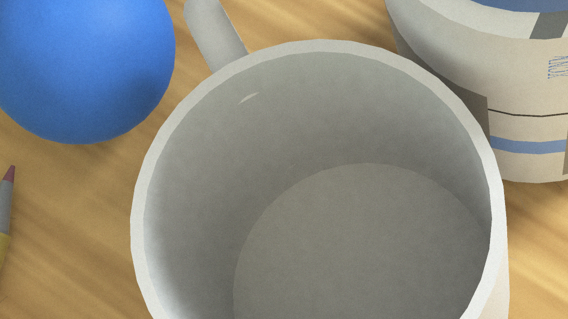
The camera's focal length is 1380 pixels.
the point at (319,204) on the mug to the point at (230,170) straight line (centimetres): 5.2
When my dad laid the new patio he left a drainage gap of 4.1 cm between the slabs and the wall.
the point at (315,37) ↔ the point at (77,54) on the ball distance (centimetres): 8.1
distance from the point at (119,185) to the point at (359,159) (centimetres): 7.5
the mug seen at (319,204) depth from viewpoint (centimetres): 40.4
